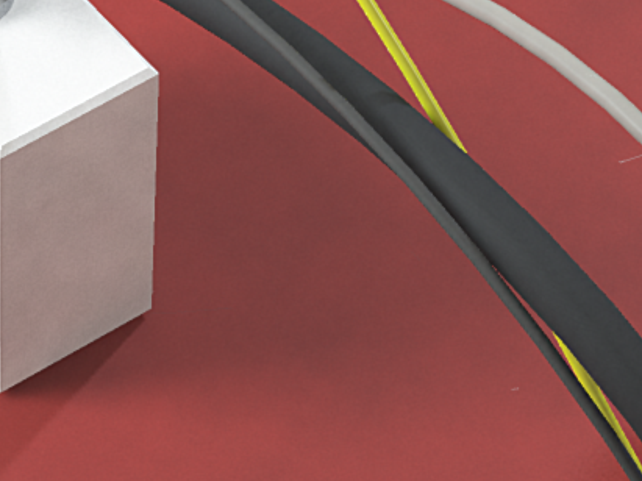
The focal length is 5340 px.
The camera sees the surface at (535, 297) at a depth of 44.5 in.
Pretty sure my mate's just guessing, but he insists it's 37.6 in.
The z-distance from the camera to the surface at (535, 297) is 44.5 in.
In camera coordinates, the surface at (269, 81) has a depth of 59.2 in.
